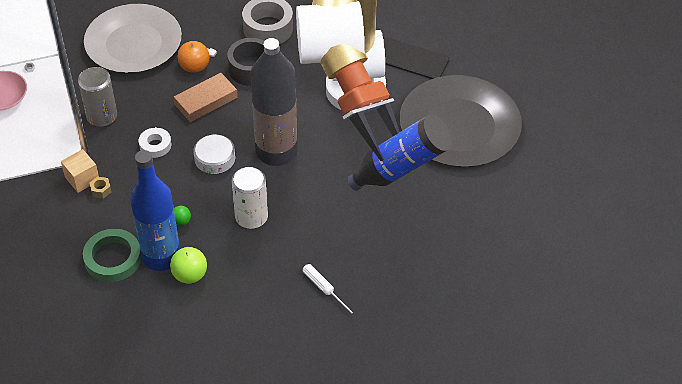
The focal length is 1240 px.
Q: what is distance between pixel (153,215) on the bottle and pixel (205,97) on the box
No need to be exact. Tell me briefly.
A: roughly 0.5 m
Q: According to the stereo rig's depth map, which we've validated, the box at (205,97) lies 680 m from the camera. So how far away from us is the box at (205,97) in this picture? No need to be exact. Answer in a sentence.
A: About 2.7 m, going by the photo. Is 680 m a typo?
